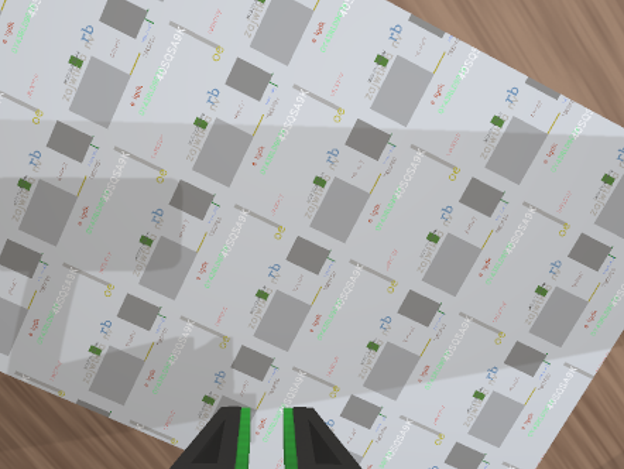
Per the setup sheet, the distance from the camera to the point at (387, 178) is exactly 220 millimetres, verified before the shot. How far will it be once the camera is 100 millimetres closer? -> 120 millimetres
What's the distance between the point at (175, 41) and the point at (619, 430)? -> Roughly 255 millimetres
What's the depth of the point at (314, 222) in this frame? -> Roughly 221 millimetres
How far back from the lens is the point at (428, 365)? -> Roughly 240 millimetres
